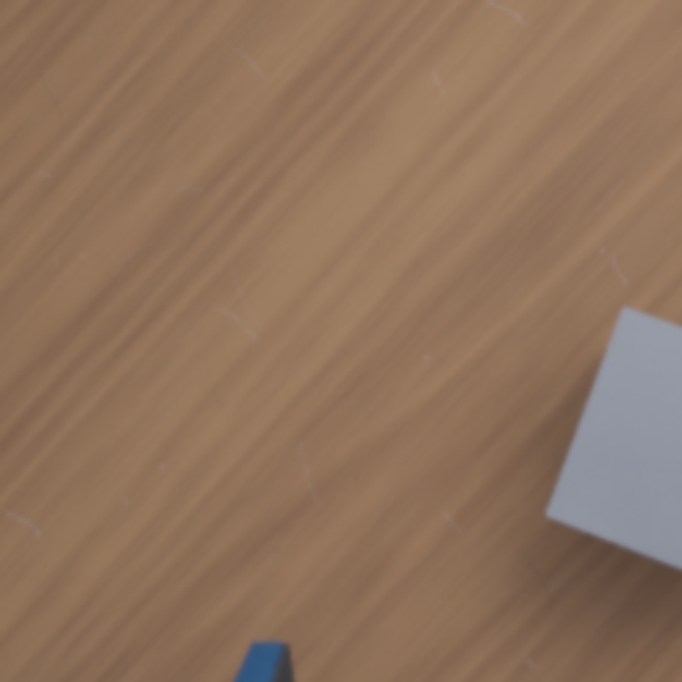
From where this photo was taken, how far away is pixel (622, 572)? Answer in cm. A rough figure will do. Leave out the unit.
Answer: 20
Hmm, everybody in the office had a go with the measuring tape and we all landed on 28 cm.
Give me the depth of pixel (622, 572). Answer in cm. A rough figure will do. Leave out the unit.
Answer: 28
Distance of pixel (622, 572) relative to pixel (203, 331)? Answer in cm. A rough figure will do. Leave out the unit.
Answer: 14
